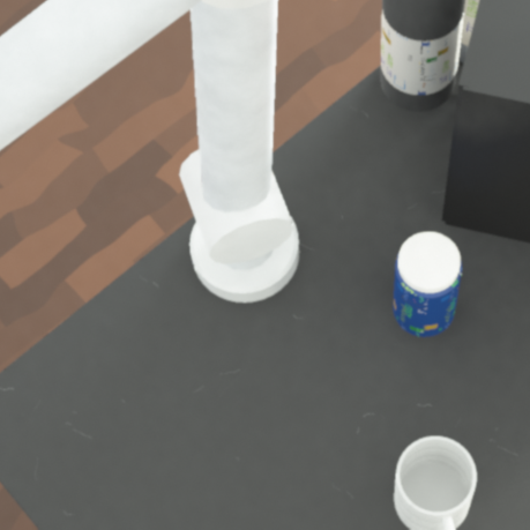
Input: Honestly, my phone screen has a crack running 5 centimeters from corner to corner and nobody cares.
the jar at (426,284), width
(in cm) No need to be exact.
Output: Approximately 6 centimeters
